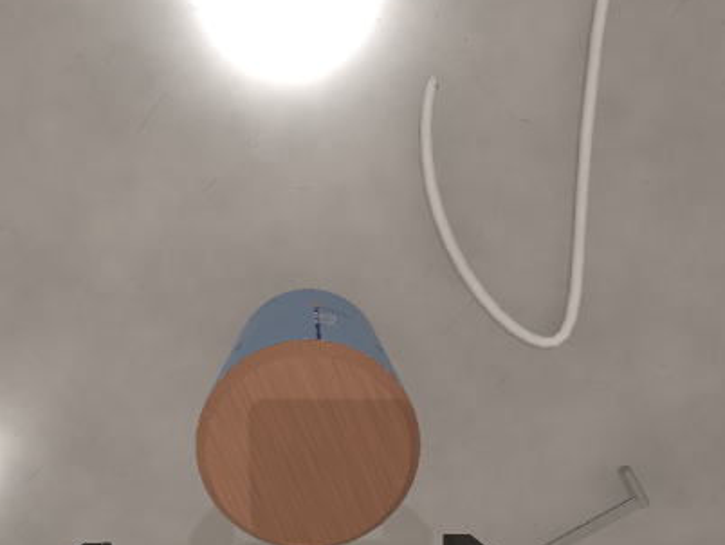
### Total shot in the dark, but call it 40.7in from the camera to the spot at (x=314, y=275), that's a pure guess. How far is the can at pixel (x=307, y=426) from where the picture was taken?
roughly 6.5in

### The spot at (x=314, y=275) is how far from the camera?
roughly 10.6in

